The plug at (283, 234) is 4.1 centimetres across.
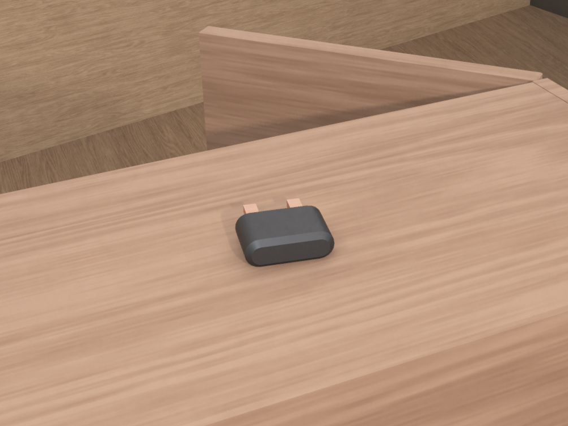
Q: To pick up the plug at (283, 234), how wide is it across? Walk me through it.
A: Physical size = 4.1 cm (from the question)
There's nothing to calculate: the width is 4.1 cm.
